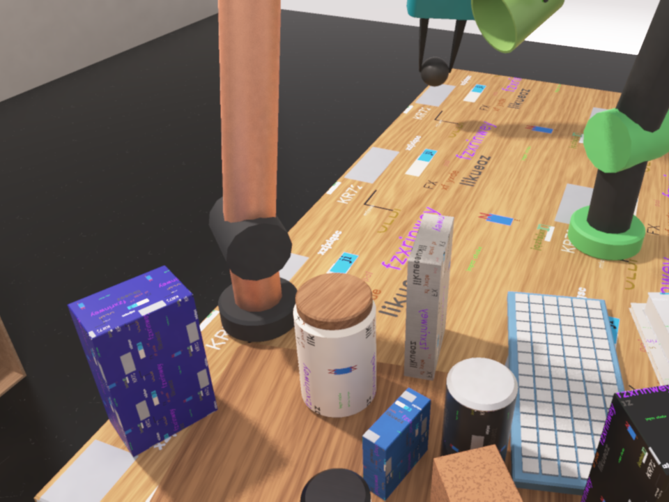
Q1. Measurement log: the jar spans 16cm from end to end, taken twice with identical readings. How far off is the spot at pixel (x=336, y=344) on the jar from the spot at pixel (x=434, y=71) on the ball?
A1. ~76cm

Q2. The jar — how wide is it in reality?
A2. ~8cm

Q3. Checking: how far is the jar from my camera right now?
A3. ~64cm

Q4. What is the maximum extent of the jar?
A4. 16cm

